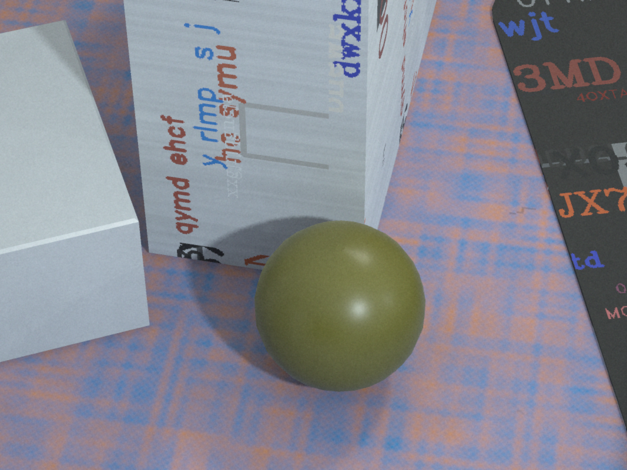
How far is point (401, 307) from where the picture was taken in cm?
46 cm
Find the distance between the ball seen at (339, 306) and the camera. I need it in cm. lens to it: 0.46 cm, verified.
About 45.4 cm, going by the photo. Is 0.46 cm a typo?
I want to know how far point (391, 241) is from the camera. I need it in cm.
46.9 cm
